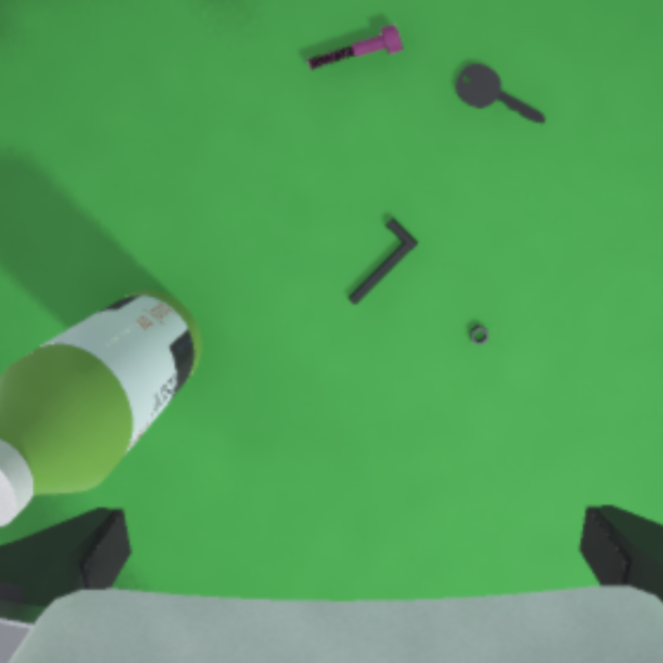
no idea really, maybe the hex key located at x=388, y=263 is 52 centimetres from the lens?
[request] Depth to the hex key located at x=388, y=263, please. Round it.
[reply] Its depth is about 33 centimetres.
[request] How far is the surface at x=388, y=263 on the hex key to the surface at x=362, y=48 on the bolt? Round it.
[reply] My estimate is 12 centimetres.
